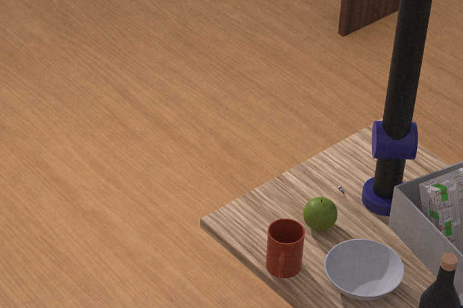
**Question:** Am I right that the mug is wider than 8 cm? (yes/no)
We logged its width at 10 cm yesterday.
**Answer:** yes

